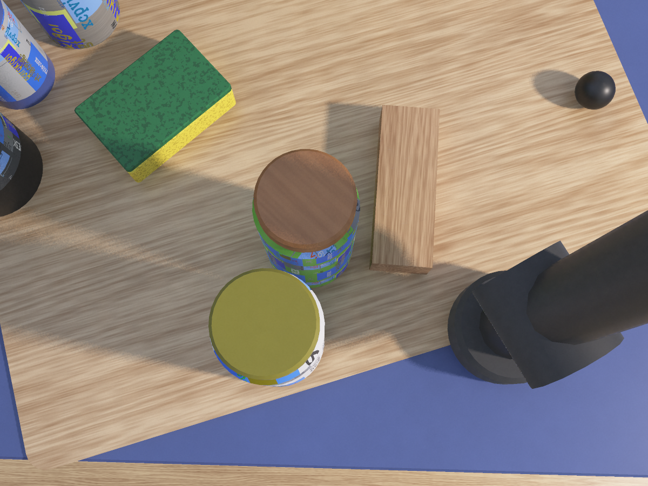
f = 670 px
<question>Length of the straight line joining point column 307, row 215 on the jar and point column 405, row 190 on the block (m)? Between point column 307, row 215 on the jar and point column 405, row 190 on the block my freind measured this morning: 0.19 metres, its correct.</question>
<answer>0.19 metres, going by the figure you gave.</answer>
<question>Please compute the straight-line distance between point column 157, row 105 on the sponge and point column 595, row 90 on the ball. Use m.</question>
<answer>0.464 metres</answer>
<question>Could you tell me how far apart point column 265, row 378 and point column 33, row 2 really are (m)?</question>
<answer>Straight line: 0.455 metres.</answer>
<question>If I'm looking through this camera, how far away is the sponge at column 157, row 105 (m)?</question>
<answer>0.699 metres.</answer>
